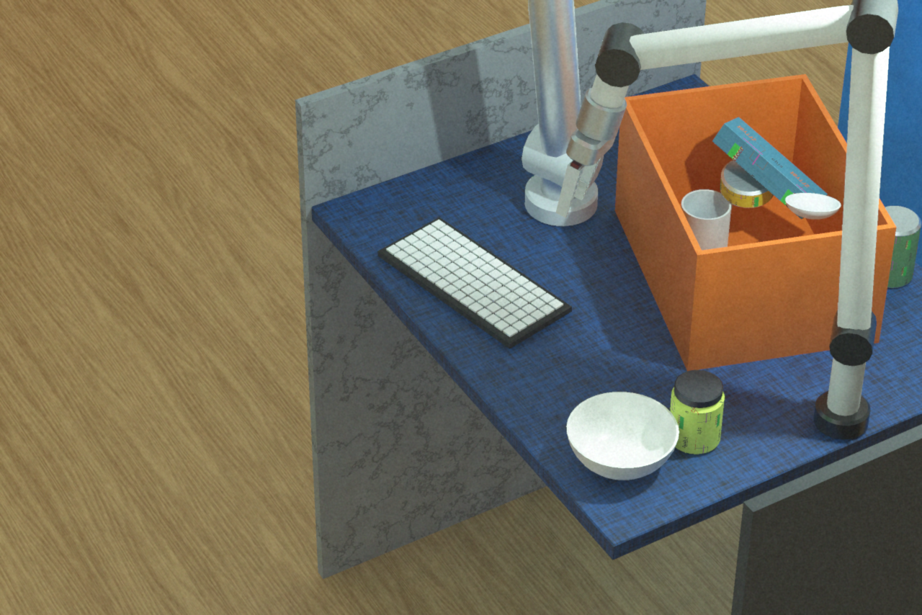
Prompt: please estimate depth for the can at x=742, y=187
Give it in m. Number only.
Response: 3.71

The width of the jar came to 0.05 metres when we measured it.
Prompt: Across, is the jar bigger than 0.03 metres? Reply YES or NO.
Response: YES

